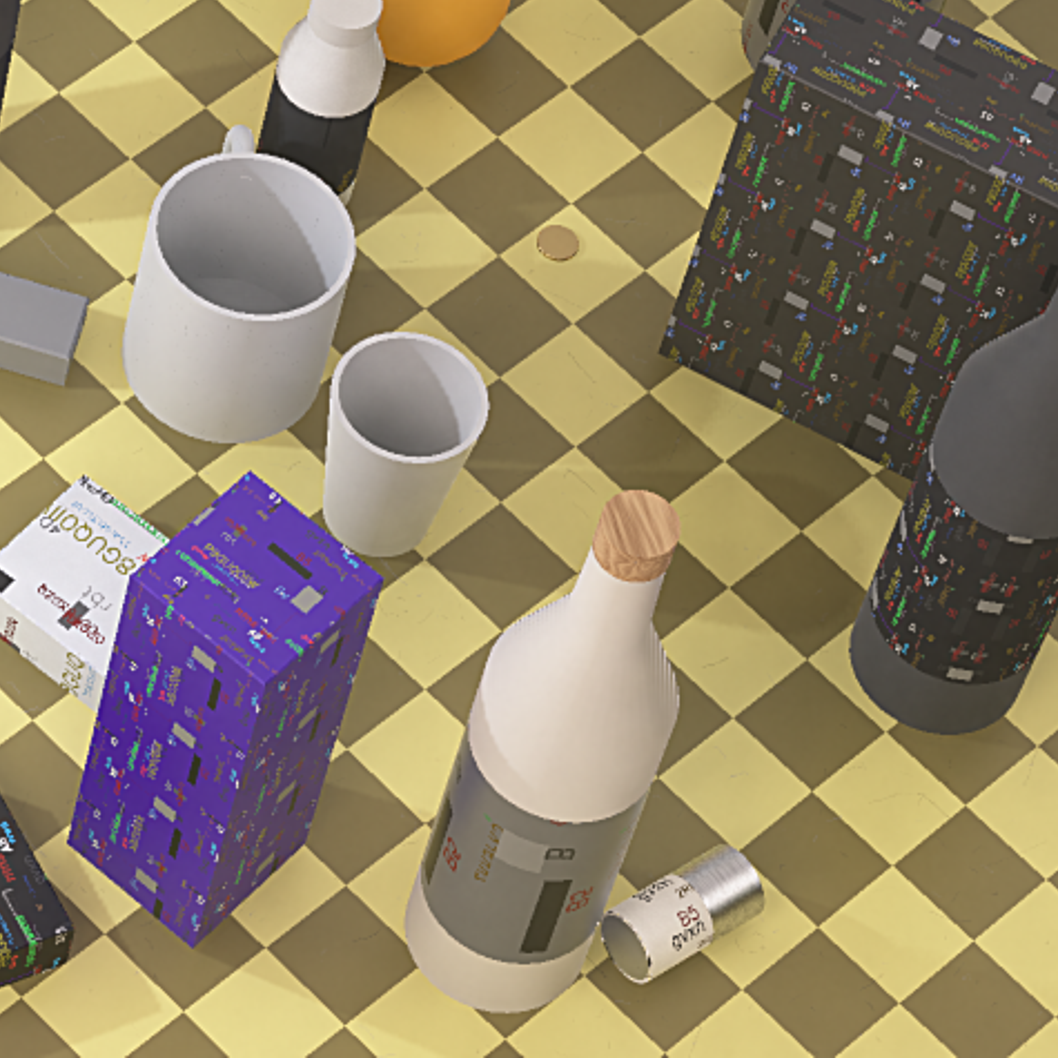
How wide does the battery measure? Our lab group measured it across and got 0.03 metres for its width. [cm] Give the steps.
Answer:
Real size = 3.0 cm (your figure)
There's nothing to calculate: the width is 3.0 cm.
